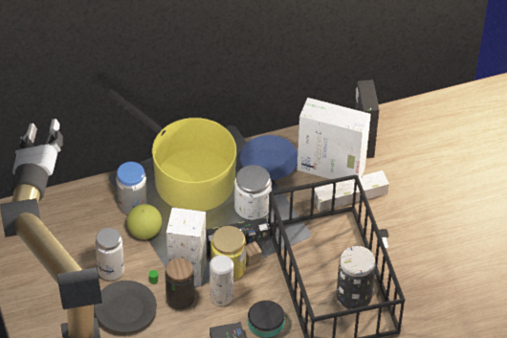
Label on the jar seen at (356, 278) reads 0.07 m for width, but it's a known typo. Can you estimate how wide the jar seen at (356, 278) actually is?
roughly 0.08 m
